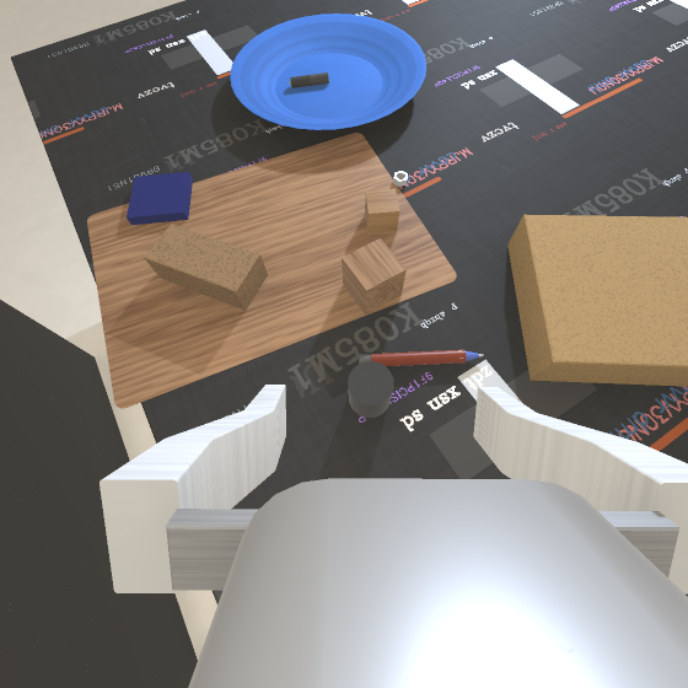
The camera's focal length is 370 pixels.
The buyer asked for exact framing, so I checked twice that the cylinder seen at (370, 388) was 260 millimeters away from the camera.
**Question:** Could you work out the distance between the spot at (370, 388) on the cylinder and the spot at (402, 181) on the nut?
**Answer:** 239 millimeters

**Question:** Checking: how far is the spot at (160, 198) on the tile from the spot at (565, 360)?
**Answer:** 398 millimeters

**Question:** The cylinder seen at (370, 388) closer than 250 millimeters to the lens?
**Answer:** no

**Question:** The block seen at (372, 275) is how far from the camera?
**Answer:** 297 millimeters

